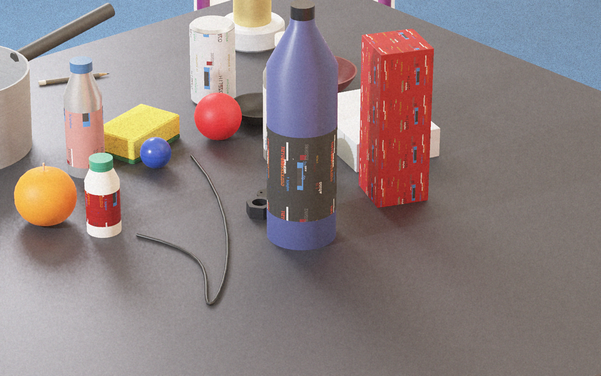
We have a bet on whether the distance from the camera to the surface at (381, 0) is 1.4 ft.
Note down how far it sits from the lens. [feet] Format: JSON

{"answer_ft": 12.5}

